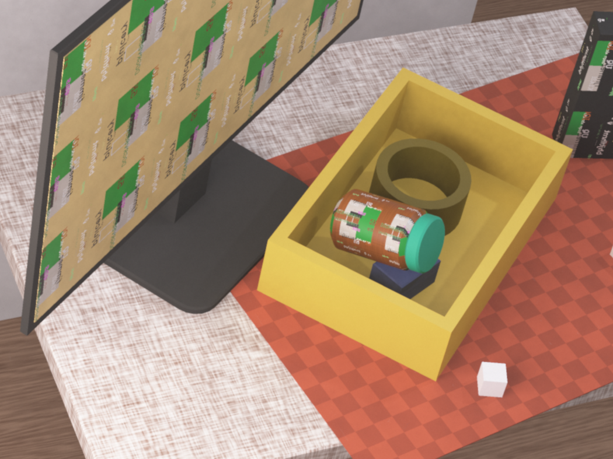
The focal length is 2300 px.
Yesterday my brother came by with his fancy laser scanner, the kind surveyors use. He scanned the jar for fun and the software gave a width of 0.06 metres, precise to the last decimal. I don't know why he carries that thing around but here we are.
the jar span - 0.11 metres
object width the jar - 0.06 metres
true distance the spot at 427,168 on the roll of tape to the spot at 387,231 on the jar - 0.17 metres
